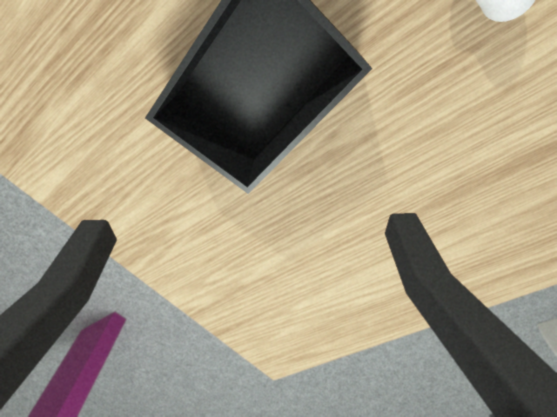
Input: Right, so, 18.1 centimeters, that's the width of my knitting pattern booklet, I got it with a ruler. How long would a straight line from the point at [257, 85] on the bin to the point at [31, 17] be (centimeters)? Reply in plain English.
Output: approx 18.1 centimeters
